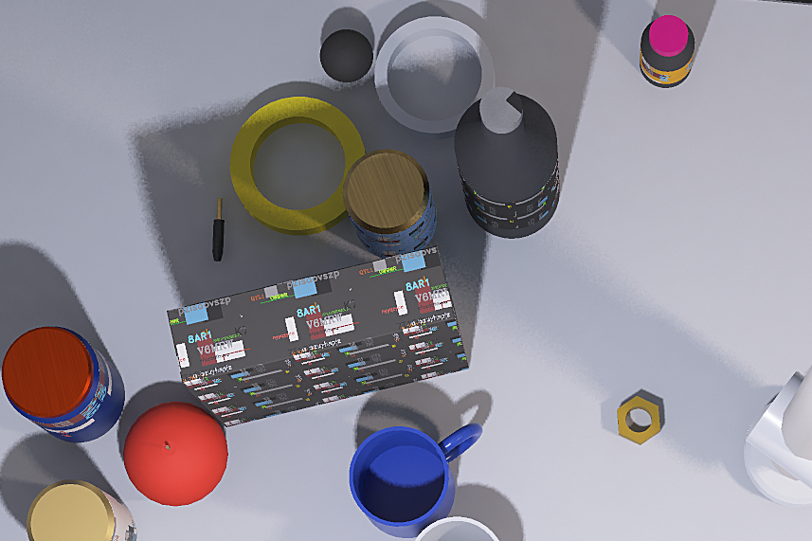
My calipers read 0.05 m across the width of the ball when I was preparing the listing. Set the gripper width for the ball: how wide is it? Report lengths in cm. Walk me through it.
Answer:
Actual span = 5.0 cm (as stated)
There's nothing to calculate: the width is 5.0 cm.
